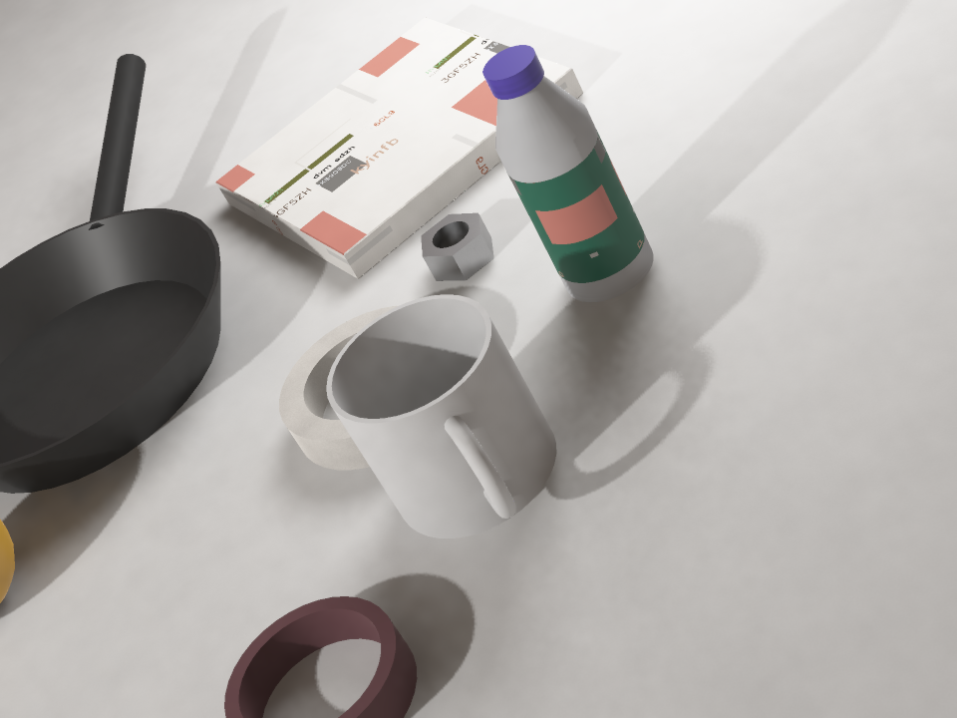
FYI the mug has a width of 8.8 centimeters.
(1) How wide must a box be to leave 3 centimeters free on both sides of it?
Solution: 14.8 centimeters
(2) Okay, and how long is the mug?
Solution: 12.5 centimeters
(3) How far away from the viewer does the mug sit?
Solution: 89.2 centimeters
